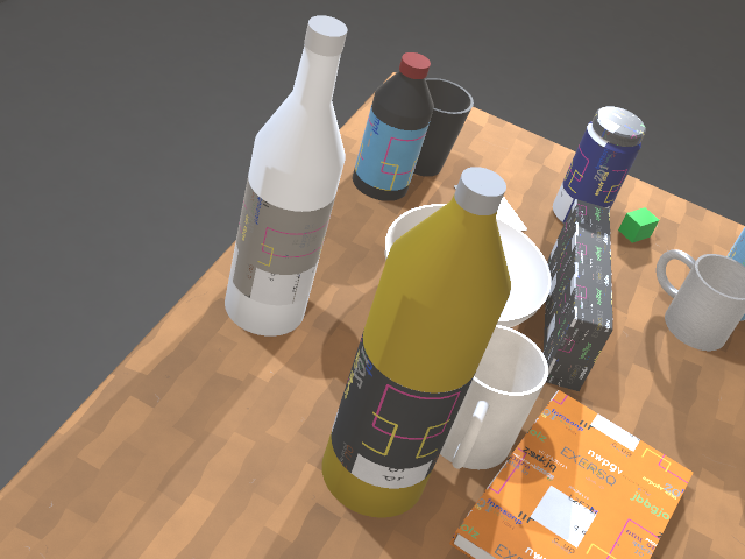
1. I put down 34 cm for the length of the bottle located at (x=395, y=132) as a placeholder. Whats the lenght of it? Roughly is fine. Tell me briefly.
About 17 cm.
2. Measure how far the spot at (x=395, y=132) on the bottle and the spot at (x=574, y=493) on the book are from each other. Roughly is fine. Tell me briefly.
Close to 42 cm.
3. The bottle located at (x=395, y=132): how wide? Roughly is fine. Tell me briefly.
About 6 cm across.
